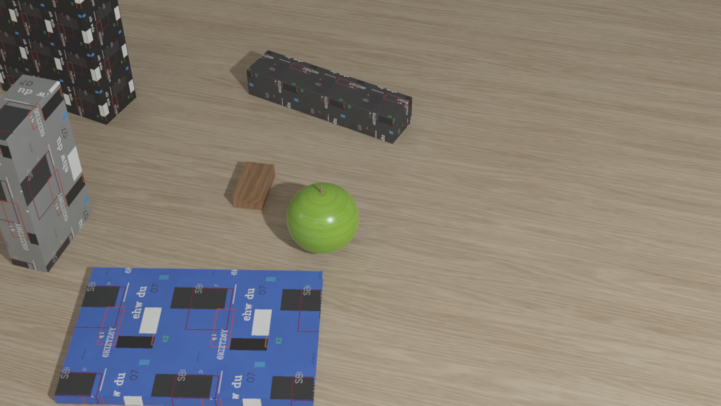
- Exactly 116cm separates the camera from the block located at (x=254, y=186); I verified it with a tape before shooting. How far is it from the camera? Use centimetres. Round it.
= 116
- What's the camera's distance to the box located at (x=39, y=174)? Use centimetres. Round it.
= 103
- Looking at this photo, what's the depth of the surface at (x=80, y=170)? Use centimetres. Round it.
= 111
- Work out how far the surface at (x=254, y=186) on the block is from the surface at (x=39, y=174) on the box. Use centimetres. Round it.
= 24
